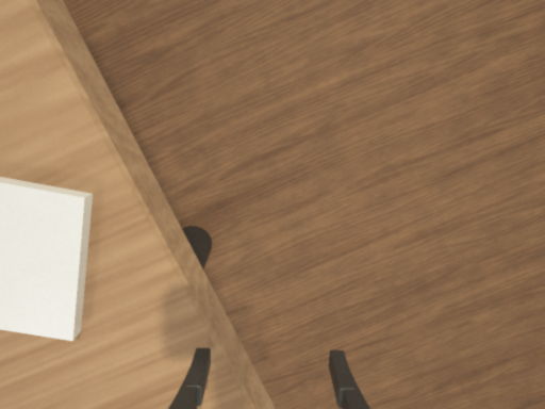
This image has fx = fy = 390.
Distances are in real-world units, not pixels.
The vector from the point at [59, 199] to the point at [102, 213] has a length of 1.7 cm.
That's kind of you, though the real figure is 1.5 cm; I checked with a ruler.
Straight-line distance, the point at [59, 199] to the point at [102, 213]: 1.5 cm.
